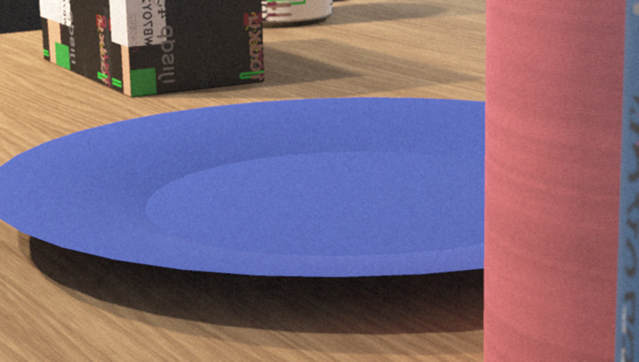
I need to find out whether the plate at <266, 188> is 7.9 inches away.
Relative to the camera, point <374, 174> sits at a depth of 18.5 inches.
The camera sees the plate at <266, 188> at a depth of 18 inches.
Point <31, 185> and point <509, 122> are 7.8 inches apart.
